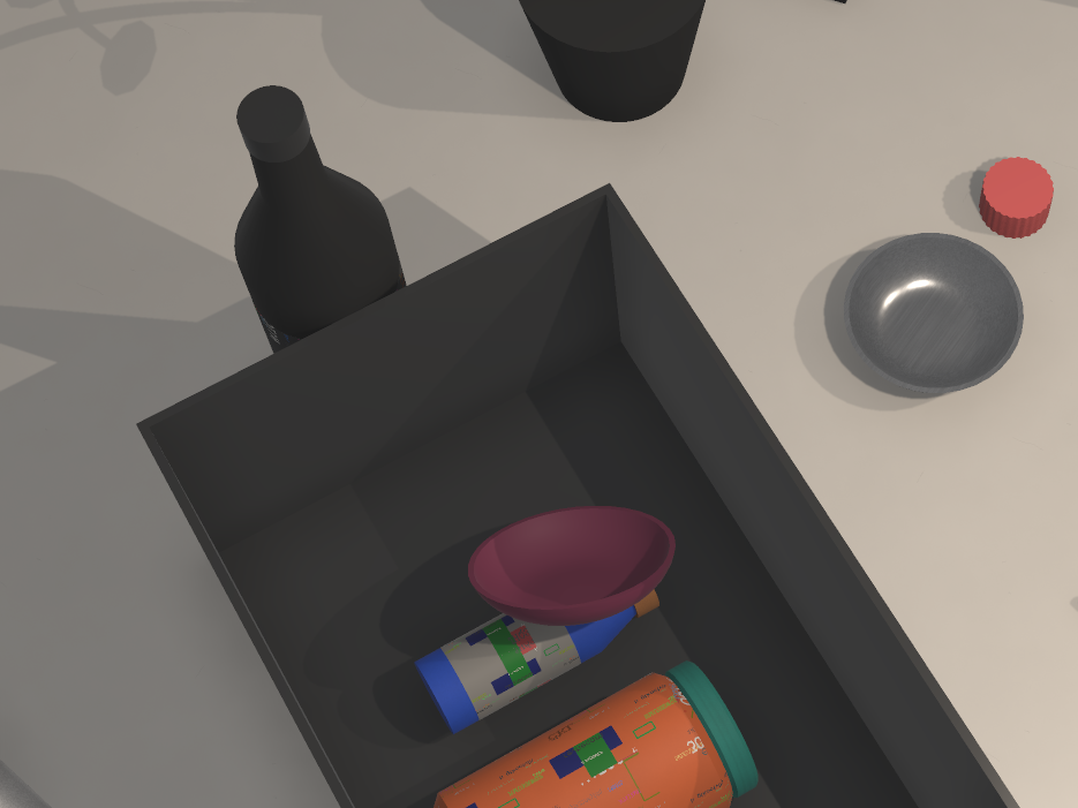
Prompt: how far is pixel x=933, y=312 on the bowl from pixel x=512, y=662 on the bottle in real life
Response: 0.32 m

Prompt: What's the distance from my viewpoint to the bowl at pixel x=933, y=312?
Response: 1.35 m

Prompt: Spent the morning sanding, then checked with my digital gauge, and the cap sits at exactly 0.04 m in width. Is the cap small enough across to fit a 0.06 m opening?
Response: yes

